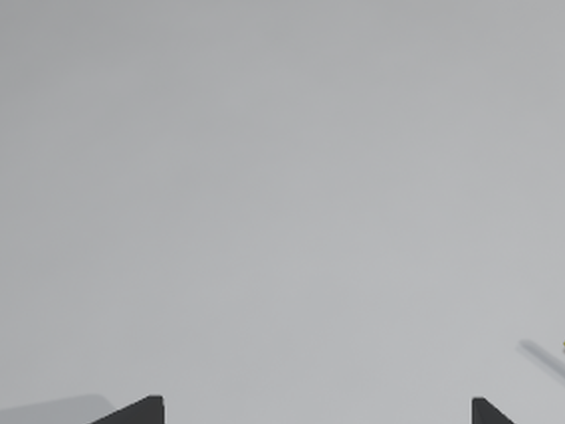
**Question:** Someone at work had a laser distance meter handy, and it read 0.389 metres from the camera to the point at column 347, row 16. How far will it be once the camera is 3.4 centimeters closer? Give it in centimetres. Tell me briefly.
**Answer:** Going by the figure you gave, it's 35.5 centimeters.

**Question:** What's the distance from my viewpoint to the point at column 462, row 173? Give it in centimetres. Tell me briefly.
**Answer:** The camera is 31.1 centimeters from the point at column 462, row 173.

